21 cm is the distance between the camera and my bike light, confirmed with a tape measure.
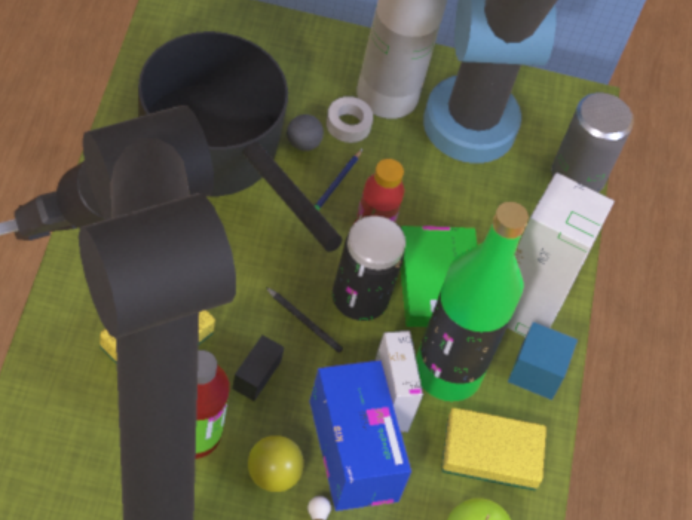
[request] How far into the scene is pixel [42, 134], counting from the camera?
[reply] 289.9 cm.
